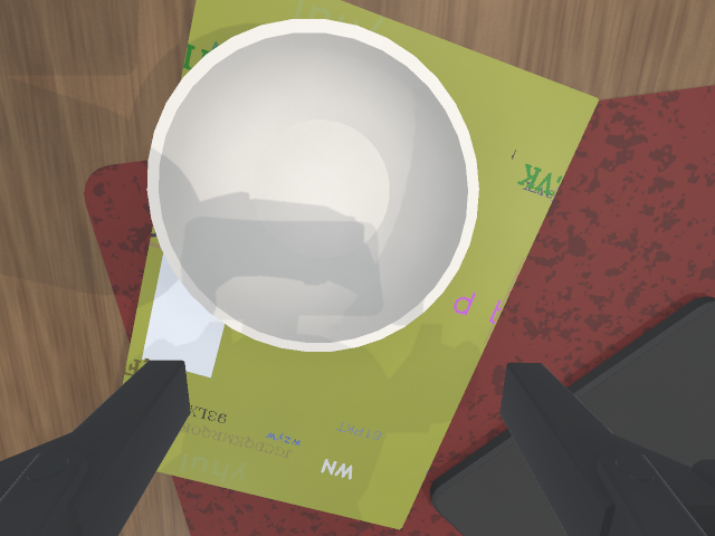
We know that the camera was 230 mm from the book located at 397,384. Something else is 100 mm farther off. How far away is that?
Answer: 330 mm.
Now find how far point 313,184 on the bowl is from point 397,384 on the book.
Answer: 117 mm.
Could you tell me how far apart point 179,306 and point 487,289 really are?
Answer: 158 mm.
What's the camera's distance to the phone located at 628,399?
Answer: 240 mm.
